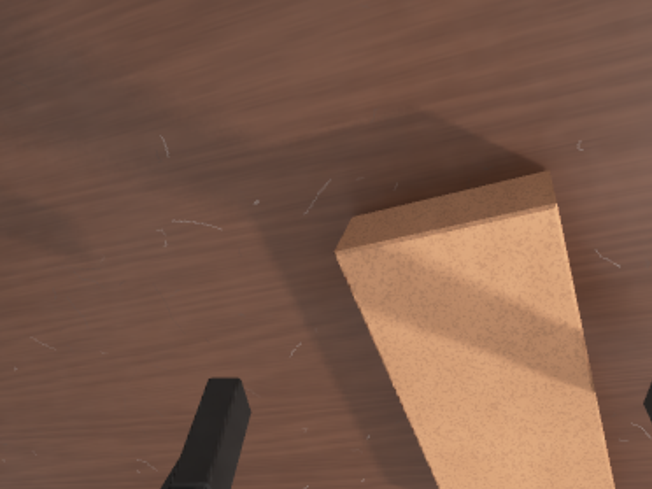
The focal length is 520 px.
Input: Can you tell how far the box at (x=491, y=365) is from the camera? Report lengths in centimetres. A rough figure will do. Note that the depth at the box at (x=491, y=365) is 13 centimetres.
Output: It's 13 centimetres.
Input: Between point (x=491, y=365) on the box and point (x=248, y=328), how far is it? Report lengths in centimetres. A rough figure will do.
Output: I get 8 centimetres.
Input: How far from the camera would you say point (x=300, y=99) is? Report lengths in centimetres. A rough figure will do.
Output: 13 centimetres.
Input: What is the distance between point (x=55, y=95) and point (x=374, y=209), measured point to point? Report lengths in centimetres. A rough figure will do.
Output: 9 centimetres
